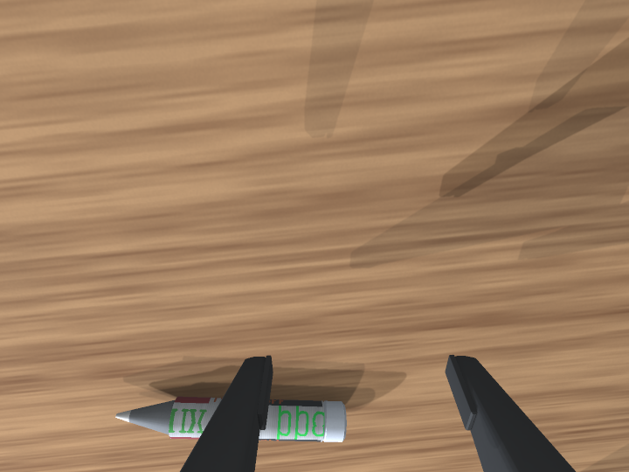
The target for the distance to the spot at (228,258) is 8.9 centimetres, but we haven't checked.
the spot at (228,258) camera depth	12.1 centimetres.
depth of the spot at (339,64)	9.4 centimetres.
